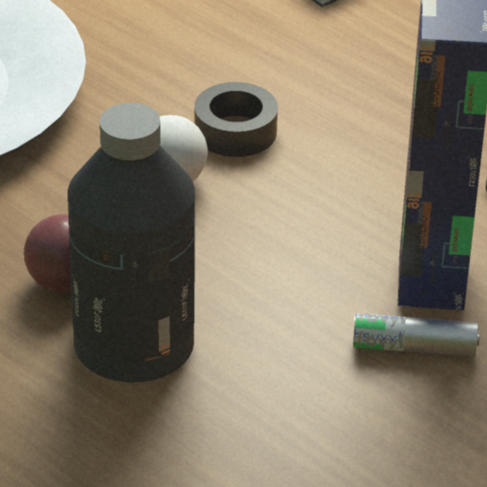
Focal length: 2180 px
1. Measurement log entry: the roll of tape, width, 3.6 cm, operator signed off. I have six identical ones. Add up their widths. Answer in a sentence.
Going by the figure you gave, it's 21.6 cm.
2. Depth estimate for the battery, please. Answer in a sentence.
That's 85.1 cm.
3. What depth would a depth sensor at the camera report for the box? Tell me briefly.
Depth: 82.8 cm.
